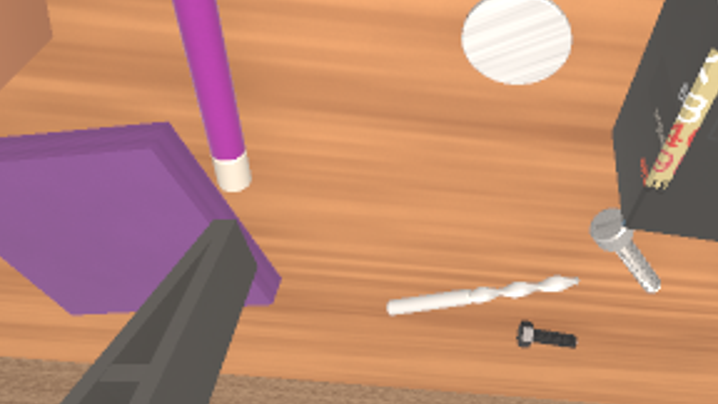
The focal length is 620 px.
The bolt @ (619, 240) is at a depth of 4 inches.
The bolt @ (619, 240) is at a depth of 4 inches.
